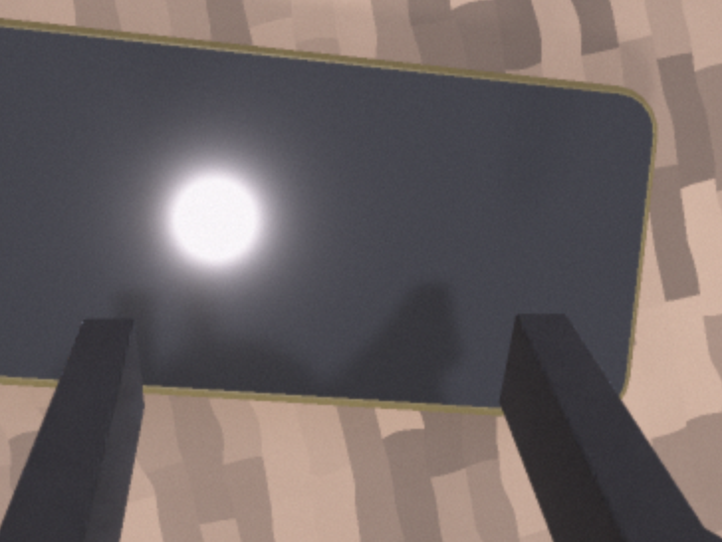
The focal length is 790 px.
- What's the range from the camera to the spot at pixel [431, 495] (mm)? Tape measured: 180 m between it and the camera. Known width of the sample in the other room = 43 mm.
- About 176 mm, going by the photo. Is 180 m a typo?
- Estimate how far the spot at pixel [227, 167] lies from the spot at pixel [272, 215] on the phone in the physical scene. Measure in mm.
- Approx. 13 mm.
